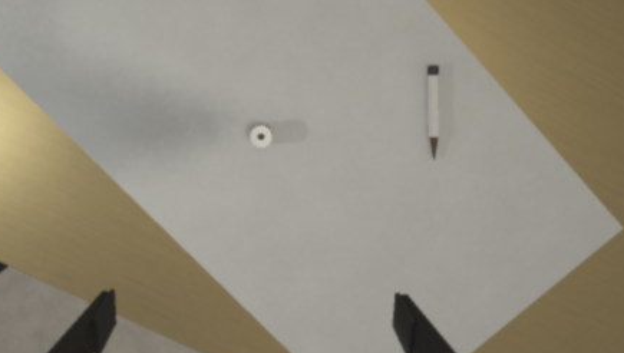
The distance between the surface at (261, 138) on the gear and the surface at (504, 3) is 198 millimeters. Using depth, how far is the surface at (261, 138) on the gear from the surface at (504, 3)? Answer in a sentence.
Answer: The distance from the surface at (261, 138) on the gear to the surface at (504, 3) is 198 millimeters.
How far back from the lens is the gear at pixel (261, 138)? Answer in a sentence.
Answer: The range from the camera to the gear at pixel (261, 138) is 330 millimeters.
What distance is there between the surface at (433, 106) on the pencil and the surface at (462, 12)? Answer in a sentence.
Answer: As the crow flies, the surface at (433, 106) on the pencil to the surface at (462, 12) is 70 millimeters.
